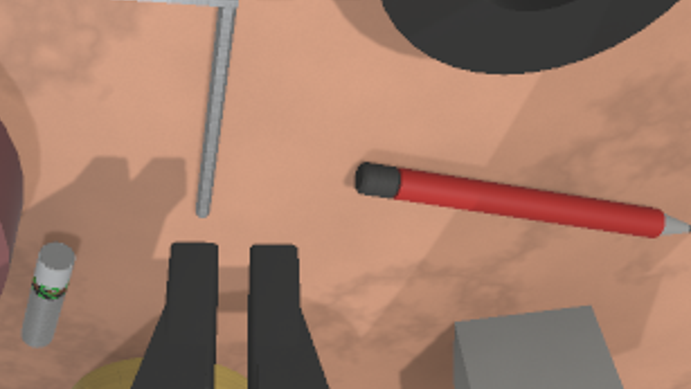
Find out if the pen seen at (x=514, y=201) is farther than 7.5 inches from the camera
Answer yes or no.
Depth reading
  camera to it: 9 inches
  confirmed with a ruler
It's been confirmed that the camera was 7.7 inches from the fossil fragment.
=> Yes
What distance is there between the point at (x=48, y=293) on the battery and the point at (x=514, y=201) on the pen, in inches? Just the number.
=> 5.6
